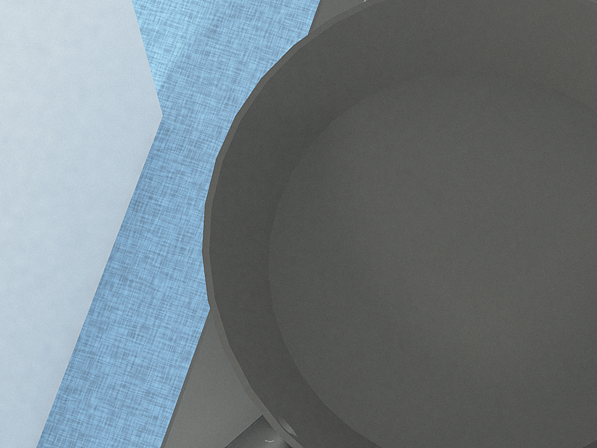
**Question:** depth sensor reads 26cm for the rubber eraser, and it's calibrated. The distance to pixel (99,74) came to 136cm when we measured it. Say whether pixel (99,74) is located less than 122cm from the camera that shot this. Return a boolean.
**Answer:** False

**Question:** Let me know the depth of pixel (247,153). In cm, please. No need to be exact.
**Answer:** The depth is 70cm.

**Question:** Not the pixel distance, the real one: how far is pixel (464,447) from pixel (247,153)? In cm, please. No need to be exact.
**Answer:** It comes to 18cm.

